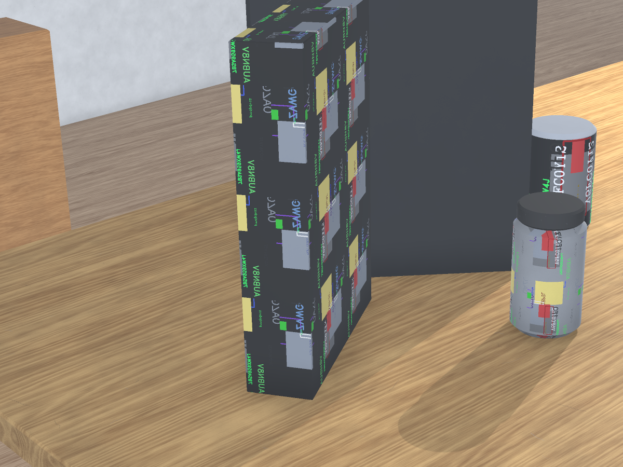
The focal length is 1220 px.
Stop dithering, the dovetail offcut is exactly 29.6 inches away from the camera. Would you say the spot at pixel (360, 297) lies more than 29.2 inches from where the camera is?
Yes

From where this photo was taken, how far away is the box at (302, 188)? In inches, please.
35.5

